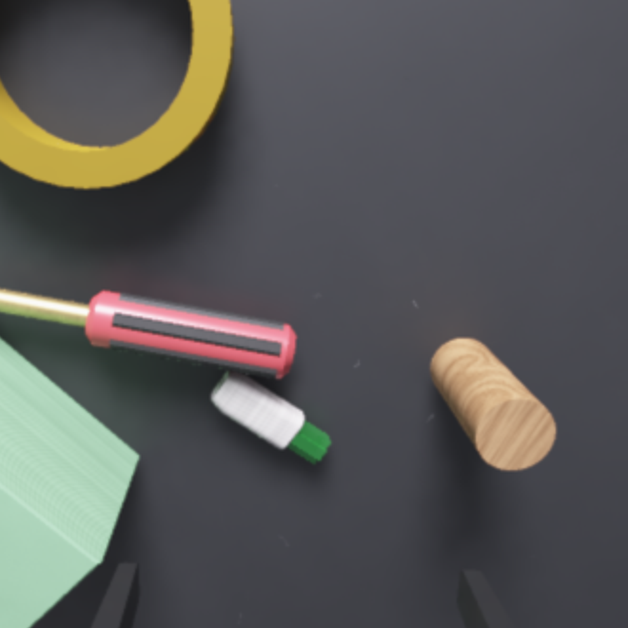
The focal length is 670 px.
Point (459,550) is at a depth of 0.304 m.
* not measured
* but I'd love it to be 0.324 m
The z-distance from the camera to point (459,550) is 0.304 m.
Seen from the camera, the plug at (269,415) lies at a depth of 0.265 m.
